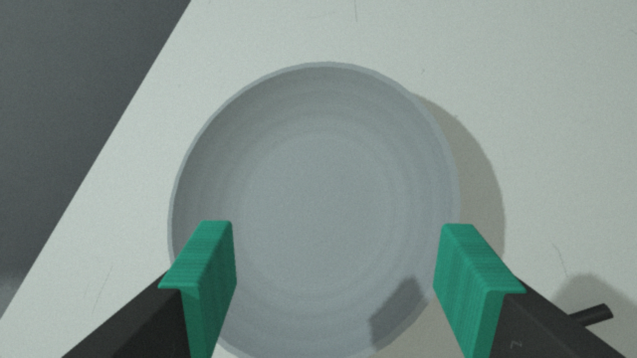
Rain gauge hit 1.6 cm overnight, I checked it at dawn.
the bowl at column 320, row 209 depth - 18.9 cm.
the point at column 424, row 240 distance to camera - 15.6 cm.
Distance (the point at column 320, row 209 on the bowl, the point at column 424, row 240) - 5.7 cm.
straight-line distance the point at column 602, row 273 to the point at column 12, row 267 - 75.1 cm.
